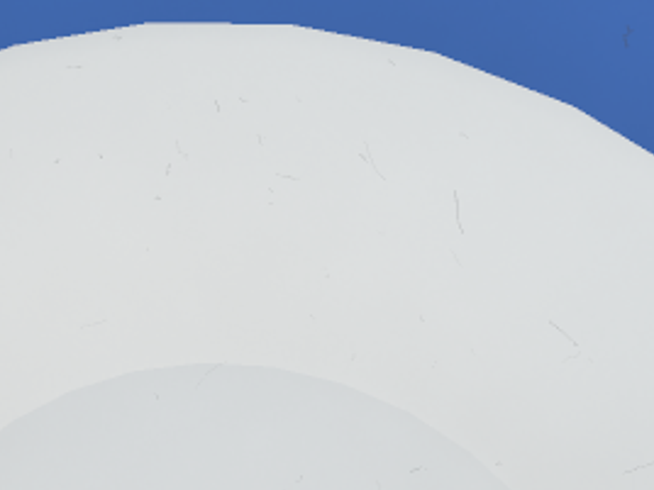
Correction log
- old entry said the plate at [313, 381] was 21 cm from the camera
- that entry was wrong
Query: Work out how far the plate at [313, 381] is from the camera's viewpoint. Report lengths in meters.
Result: 0.159 m
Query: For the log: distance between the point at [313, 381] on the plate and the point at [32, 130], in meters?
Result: 0.054 m
